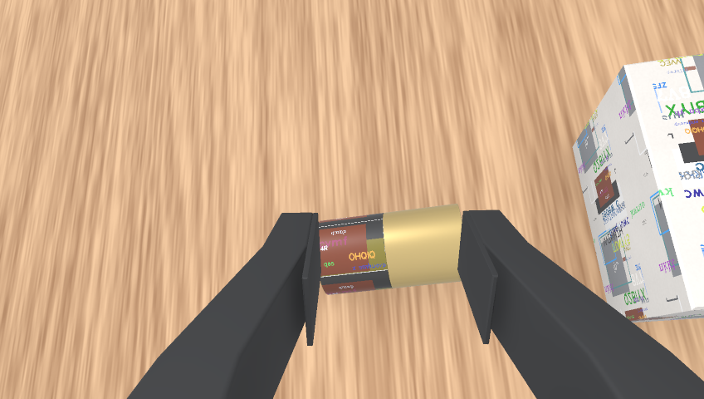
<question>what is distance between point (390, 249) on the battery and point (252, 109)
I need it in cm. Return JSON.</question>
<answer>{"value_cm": 12.3}</answer>
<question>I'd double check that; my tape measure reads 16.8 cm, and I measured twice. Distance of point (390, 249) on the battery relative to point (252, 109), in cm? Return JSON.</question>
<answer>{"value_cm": 16.8}</answer>
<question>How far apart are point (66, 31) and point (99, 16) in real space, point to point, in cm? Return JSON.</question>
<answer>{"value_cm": 3.3}</answer>
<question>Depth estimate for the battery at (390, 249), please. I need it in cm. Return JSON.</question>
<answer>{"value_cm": 25.8}</answer>
